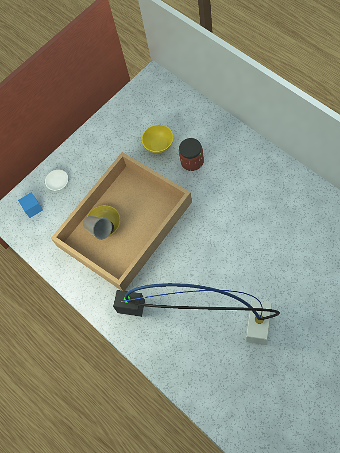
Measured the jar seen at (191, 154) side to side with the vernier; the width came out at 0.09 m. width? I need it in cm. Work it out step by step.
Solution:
True span = 9.0 cm (given)
No estimate is needed, so the answer is 9.0 cm.
